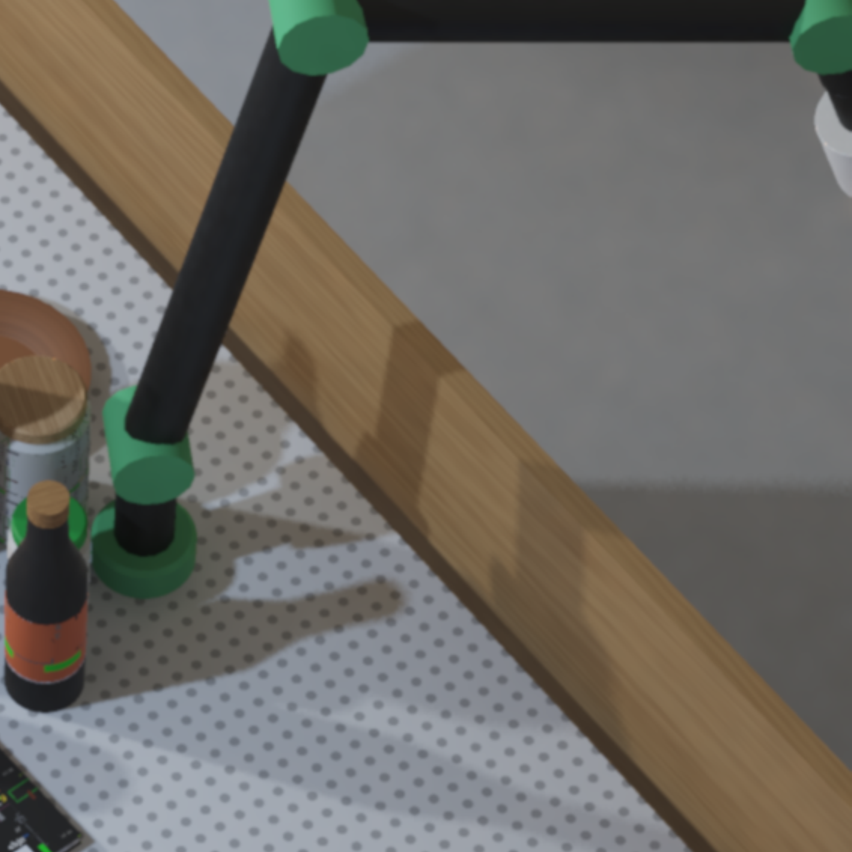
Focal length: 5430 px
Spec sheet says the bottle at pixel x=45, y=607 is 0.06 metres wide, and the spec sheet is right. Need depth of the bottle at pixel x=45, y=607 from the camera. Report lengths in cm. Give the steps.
Physical span ≈ 6.0 cm, as given
Opposite edges: (5, 596), (86, 596)
Span in the image = 86 - 5 = 81 px
Depth = focal length * physical span / span in the image = 5430 * 6.0 / 81 = 402.2 cm
